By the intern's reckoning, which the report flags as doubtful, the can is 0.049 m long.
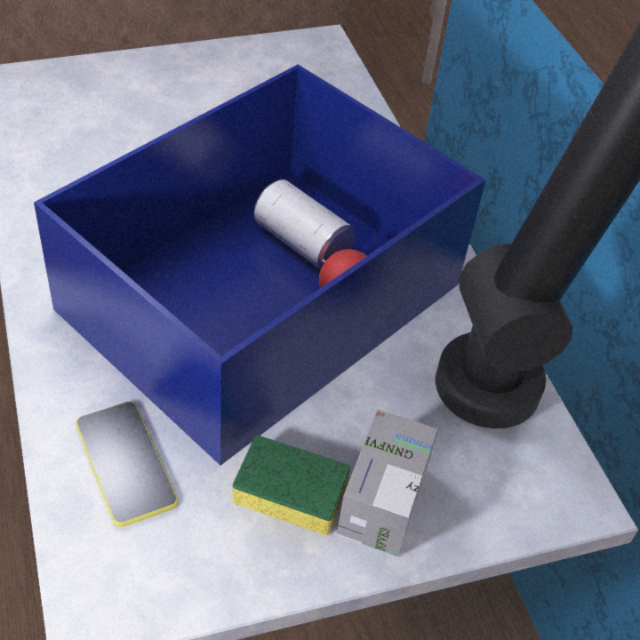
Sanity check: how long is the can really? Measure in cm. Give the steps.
Distance ≈ 120.8 cm
Endpoints: (261, 193), (339, 250)
Span in pixels = √((339 - 261)² + (250 - 193)²) = 97 px
Focal length ≈ 980 px
Actual span = distance × span in pixels / focal length = 120.8 × 97 / 980 = 12.0 cm
